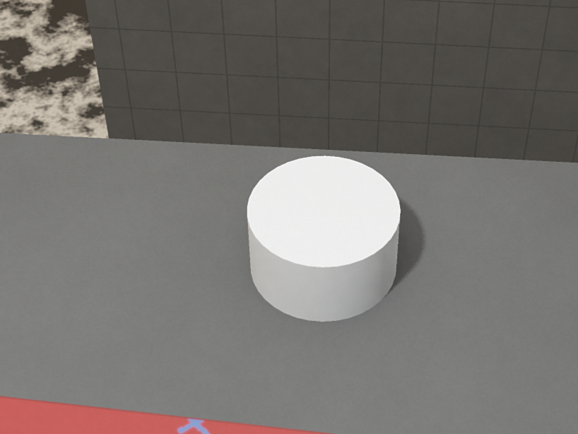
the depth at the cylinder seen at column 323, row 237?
30.2 centimeters.
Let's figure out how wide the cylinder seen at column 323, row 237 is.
3.7 centimeters.
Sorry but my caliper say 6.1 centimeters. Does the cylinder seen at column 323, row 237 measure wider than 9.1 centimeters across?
No.
